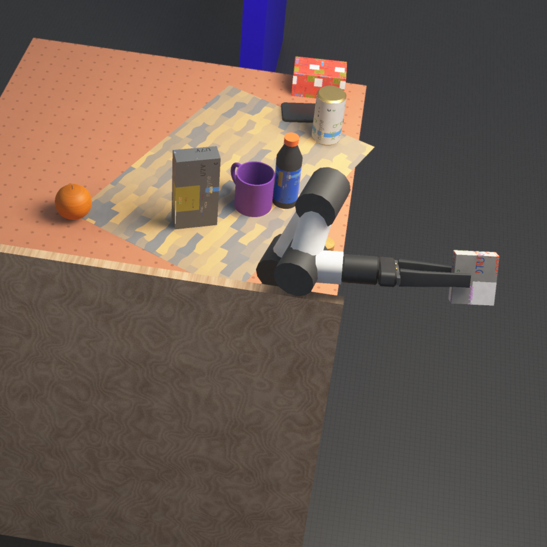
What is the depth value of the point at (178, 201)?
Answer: around 7.3 feet
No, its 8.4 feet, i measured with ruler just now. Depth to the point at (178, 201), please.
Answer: 8.4 feet
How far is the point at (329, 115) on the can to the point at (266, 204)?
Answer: around 1.1 feet
